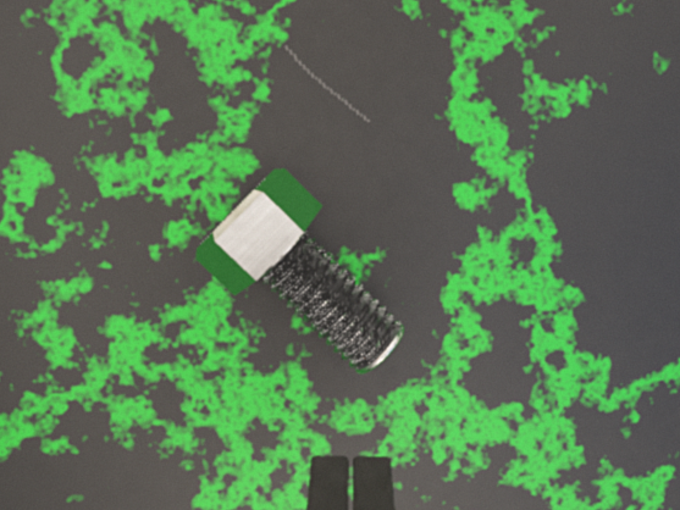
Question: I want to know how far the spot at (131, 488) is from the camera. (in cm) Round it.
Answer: roughly 23 centimeters

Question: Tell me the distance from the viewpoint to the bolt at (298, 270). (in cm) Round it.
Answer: roughly 21 centimeters

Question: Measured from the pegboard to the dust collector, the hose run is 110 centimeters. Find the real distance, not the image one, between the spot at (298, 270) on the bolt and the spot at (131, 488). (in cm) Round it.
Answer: roughly 9 centimeters

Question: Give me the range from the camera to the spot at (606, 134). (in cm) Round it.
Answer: roughly 24 centimeters

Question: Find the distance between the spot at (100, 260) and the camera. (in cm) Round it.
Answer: roughly 23 centimeters

